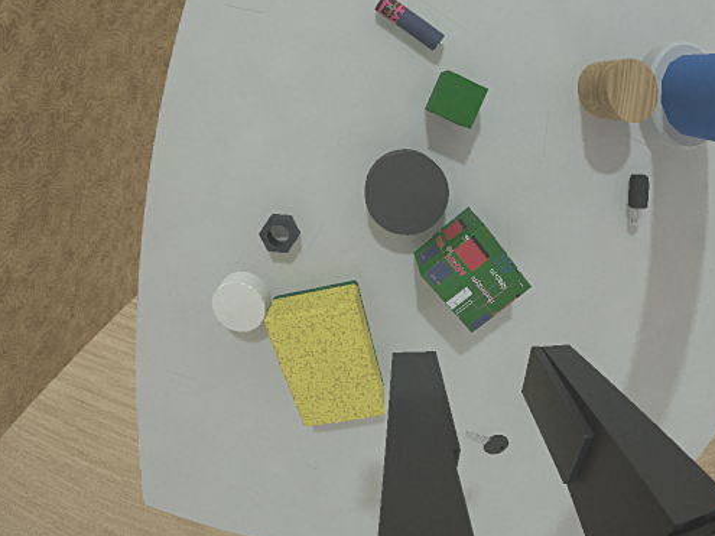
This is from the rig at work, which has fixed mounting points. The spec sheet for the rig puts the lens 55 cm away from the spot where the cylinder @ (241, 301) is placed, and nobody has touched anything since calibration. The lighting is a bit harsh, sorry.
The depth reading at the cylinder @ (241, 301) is 55 cm.
